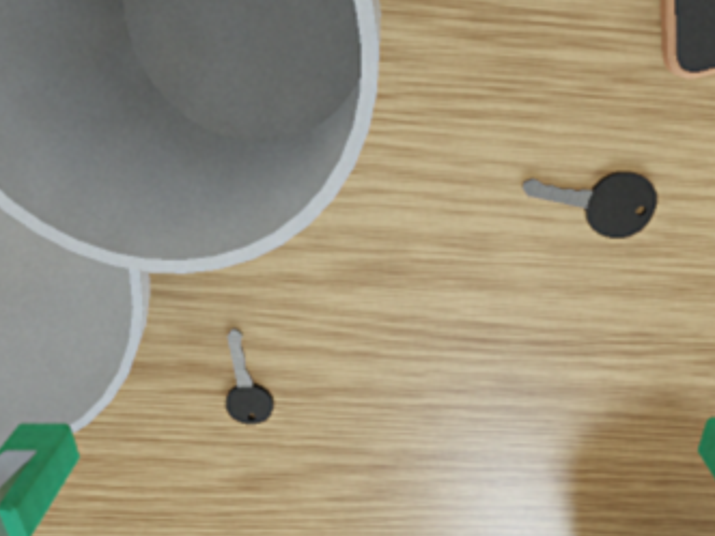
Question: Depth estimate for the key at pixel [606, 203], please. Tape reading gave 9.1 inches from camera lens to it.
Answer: 9.1 inches

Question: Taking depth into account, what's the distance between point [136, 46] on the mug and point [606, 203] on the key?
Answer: 7.2 inches

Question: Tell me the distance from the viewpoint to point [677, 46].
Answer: 7.9 inches

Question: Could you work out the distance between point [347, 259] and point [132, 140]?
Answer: 3.9 inches

